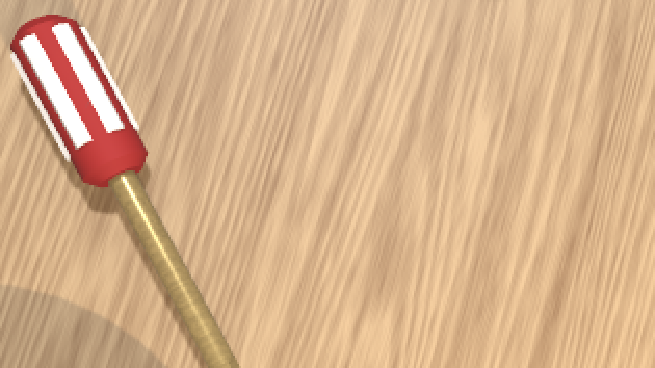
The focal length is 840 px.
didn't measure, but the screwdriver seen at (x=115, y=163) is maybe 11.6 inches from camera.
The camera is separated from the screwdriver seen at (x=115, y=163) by 9.1 inches.
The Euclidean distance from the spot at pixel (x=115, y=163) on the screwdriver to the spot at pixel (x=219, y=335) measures 2.1 inches.
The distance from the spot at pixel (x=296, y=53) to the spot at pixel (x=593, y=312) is 4.7 inches.
